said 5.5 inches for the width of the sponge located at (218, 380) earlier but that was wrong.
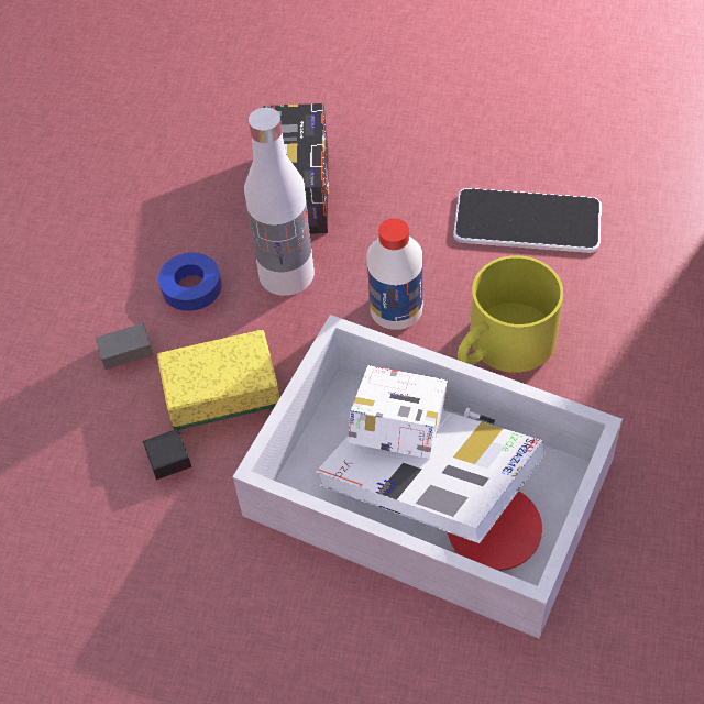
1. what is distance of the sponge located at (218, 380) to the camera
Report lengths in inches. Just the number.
48.7
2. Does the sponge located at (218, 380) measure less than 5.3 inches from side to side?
Yes
